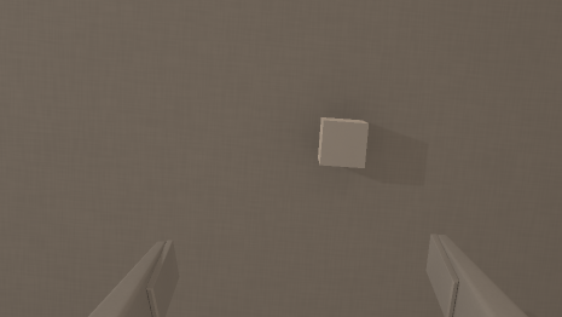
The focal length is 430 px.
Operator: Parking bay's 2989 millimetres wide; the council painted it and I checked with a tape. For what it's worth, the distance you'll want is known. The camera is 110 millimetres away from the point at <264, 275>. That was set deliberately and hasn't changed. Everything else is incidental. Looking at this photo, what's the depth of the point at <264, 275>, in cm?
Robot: 11 cm
